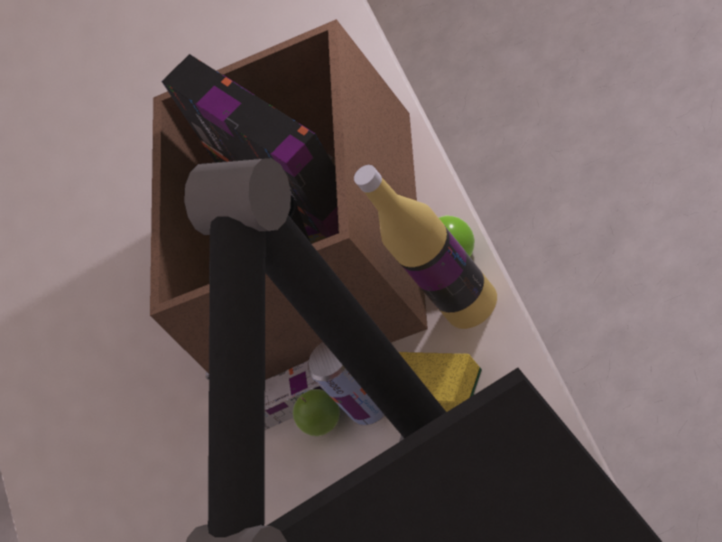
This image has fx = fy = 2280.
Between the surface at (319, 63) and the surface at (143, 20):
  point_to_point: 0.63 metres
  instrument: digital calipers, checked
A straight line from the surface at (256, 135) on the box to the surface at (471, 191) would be 1.08 metres long.
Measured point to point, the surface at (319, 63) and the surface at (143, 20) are 0.63 metres apart.
